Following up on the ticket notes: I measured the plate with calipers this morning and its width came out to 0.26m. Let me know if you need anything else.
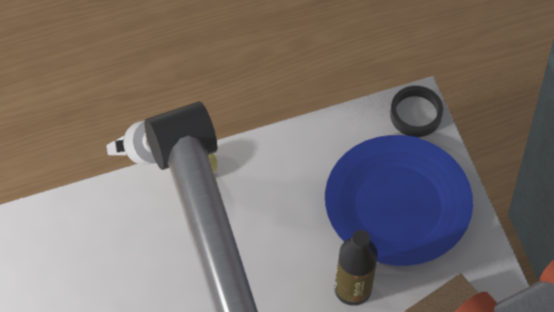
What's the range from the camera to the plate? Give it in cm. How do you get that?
Real size = 26.0 cm, as given
Edge pixels: (336, 161), (462, 236)
Apparent size = √((462 - 336)² + (236 - 161)²) = 147 px
Focal length ≈ 2550 px
Distance from the camera = focal length · real size / apparent size = 2550 · 26.0 / 147 = 451.0 cm
